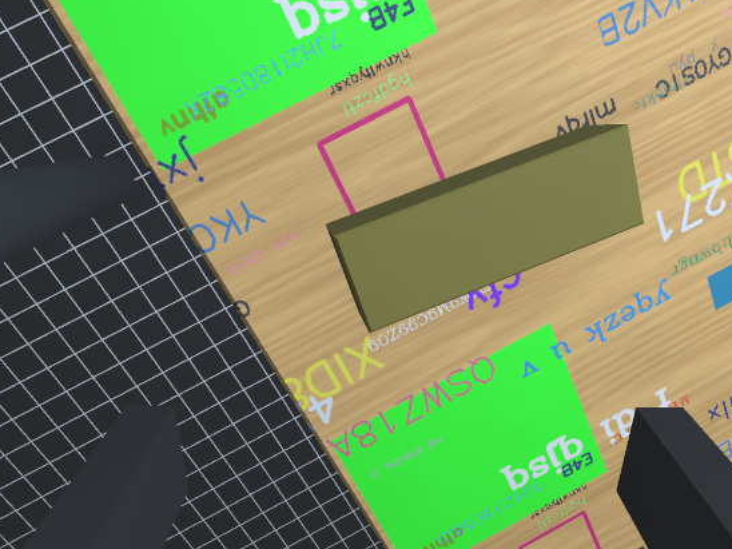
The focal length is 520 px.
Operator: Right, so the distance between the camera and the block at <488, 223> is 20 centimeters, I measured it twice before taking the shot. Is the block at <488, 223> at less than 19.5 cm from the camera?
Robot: no
